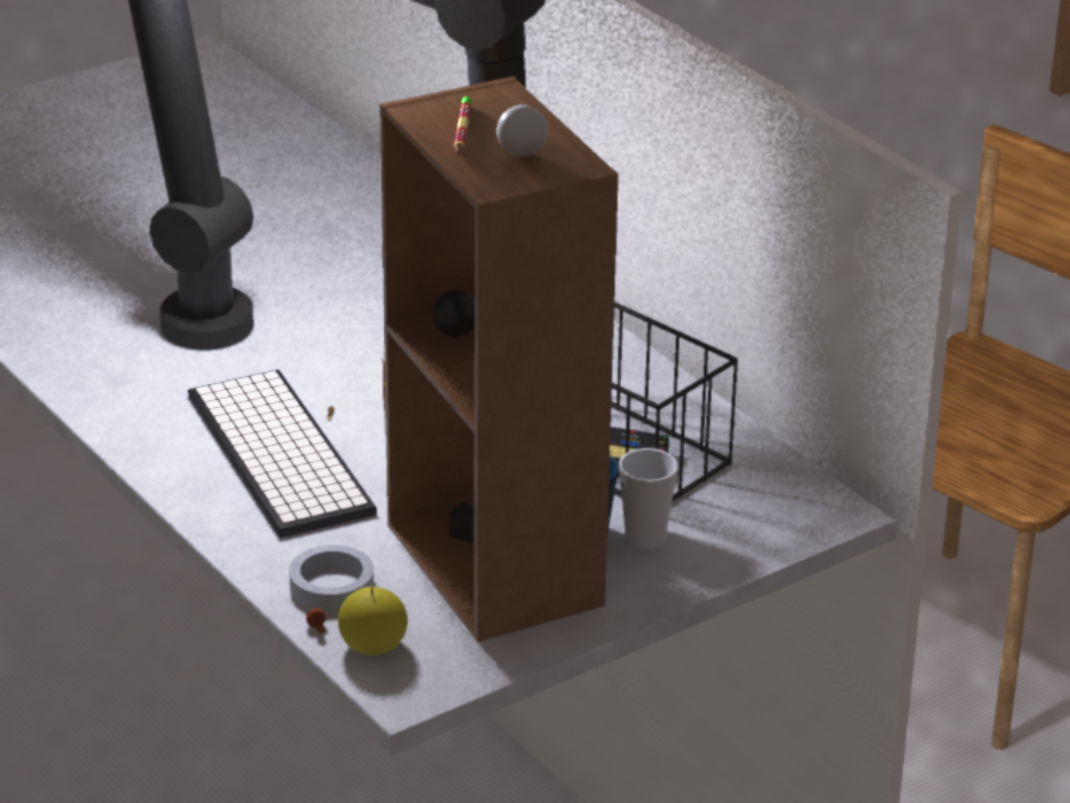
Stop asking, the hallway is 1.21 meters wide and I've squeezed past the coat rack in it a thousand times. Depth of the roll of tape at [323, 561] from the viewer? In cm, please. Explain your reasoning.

Real span ≈ 10.1 cm
Edge pixels: (289, 577), (373, 577)
Span in pixels = 373 − 289 = 84 px
Focal length ≈ 2910 px
Distance from the camera = focal length × real span / span in pixels = 2910 × 10.1 / 84 = 349.9 cm
